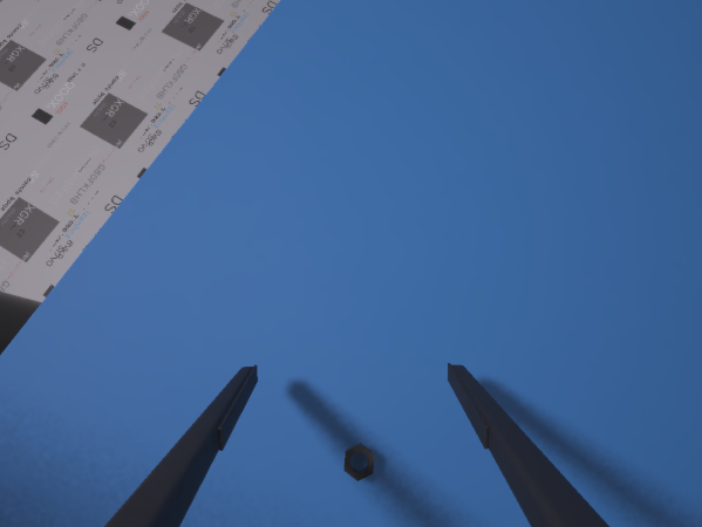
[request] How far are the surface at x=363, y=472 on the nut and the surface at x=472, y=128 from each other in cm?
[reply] around 14 cm
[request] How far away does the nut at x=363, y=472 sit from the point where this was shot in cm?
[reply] around 13.4 cm
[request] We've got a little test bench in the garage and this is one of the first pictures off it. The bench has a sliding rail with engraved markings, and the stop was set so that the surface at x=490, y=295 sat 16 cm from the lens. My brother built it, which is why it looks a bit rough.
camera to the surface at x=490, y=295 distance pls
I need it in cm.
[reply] 16 cm
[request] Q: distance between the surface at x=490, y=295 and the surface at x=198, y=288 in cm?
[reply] around 11.2 cm
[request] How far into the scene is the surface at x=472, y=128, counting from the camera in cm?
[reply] around 18.1 cm
